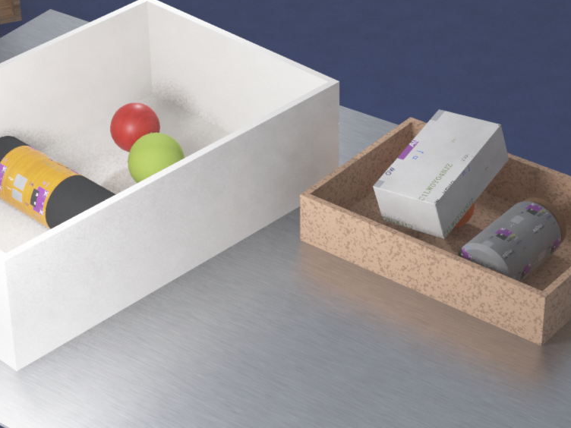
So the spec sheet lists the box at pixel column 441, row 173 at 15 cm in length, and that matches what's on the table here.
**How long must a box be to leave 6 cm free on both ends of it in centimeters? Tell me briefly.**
That would be 27 cm.

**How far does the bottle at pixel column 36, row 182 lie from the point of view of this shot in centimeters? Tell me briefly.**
The depth is 200 cm.

